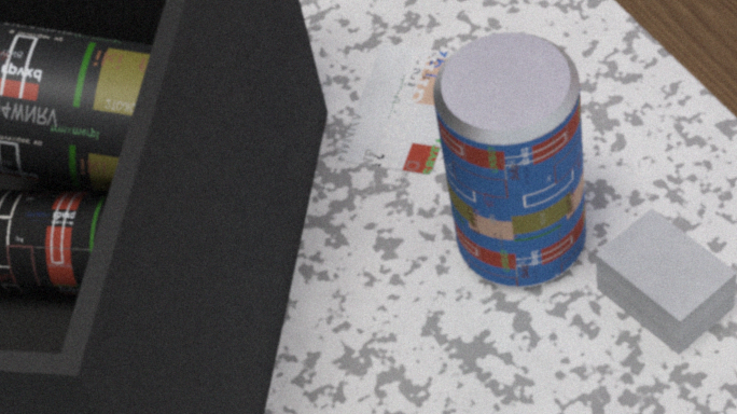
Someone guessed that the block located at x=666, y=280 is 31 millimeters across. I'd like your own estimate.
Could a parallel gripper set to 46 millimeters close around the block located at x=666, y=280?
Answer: no
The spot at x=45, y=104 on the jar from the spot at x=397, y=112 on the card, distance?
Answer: about 209 millimeters
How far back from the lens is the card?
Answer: about 851 millimeters
